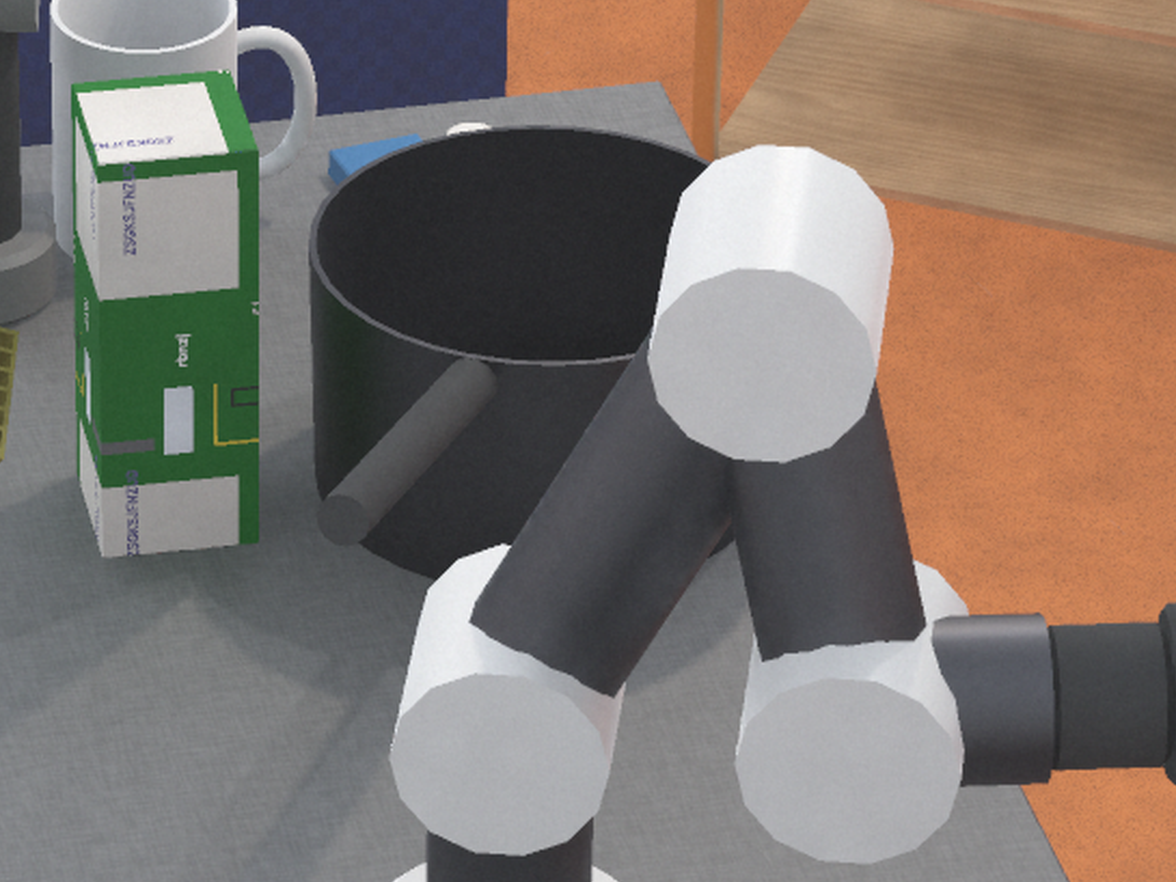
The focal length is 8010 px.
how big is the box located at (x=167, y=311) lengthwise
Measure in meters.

~0.21 m

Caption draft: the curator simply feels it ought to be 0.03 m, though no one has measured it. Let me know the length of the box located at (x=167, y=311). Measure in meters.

~0.21 m

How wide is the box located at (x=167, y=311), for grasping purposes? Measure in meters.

~0.08 m

